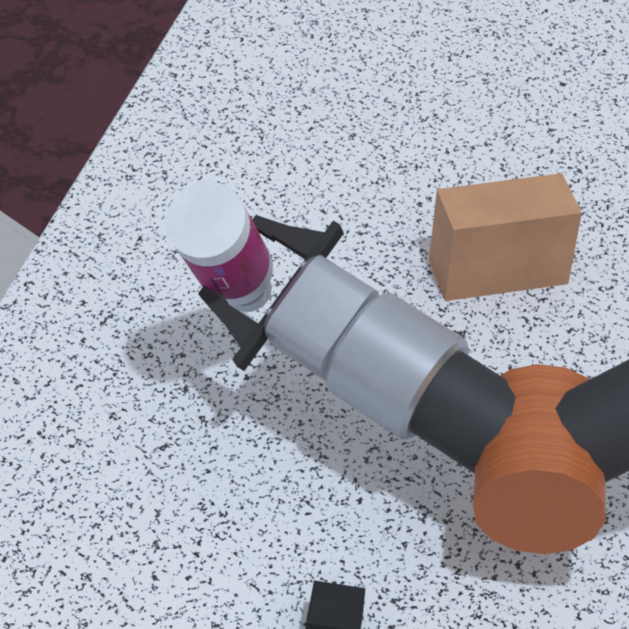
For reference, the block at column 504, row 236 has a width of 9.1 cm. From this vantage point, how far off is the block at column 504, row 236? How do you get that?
Actual size = 9.1 cm (from the question)
Edges: (430, 246), (578, 227)
Size in pixels = √((578 − 430)² + (246 − 227)²) = 149 px
Focal length ≈ 1810 px
Distance from the camera = focal length × actual size ÷ size in pixels = 1810 × 9.1 ÷ 149 = 110.5 cm
